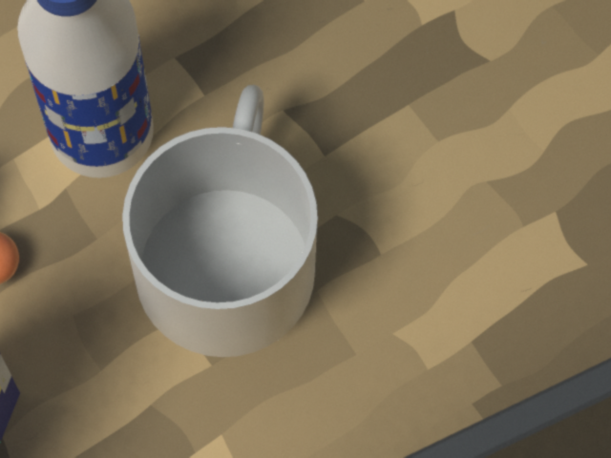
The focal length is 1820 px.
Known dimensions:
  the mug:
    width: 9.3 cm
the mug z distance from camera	91.4 cm.
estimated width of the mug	9.3 cm.
